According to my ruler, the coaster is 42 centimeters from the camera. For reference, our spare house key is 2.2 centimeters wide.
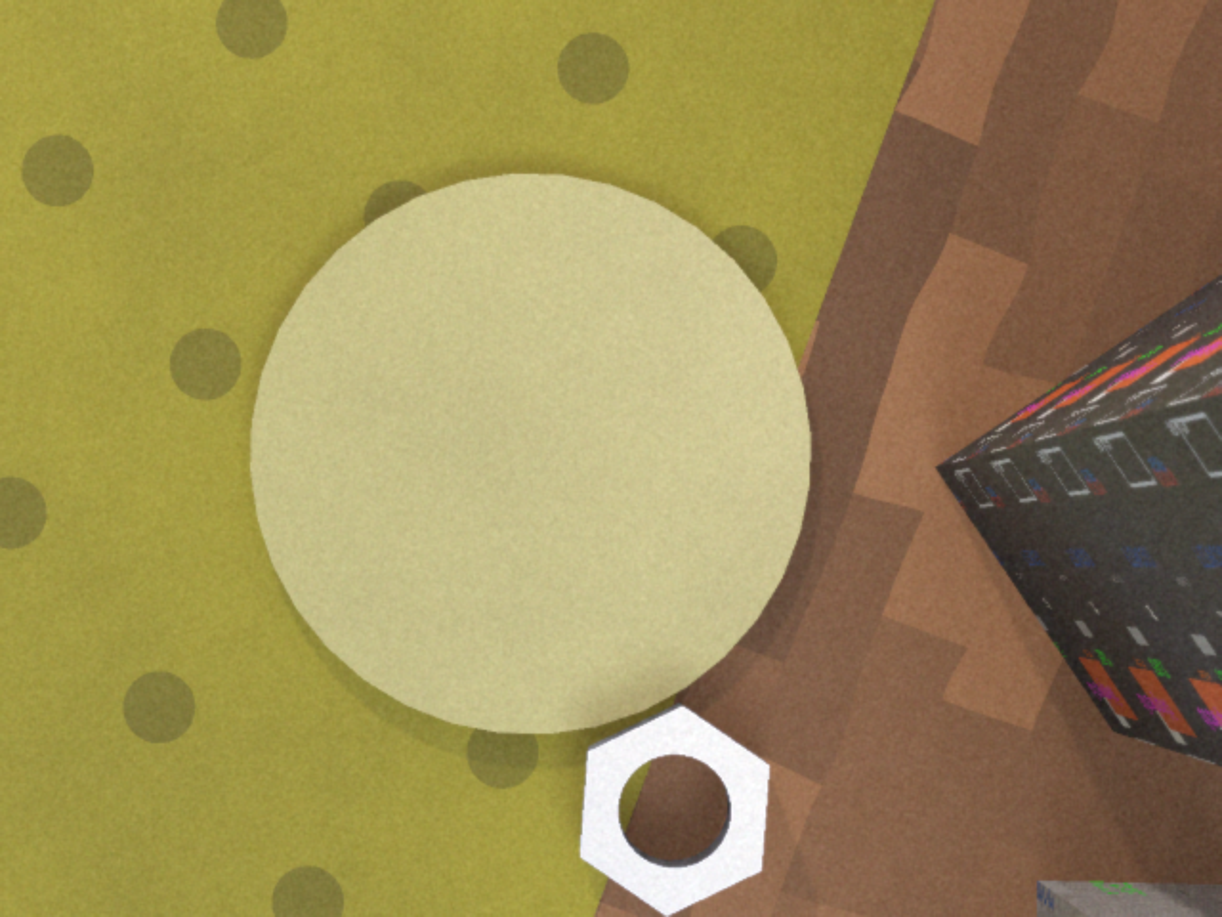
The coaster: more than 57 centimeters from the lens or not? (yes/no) no
